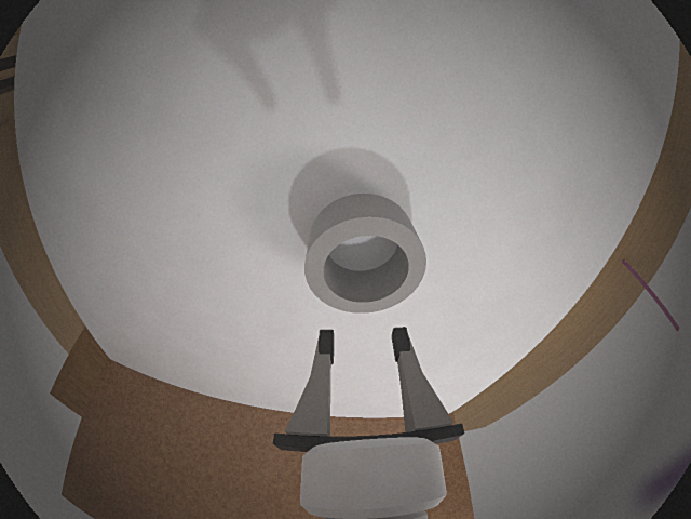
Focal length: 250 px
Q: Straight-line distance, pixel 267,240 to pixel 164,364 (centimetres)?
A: Approximately 47.2 centimeters.
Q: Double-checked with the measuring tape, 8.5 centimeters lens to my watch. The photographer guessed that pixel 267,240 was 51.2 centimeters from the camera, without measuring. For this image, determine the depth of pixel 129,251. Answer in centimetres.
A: Approximately 25 centimeters.
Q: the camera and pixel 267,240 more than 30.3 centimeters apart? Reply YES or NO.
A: NO.
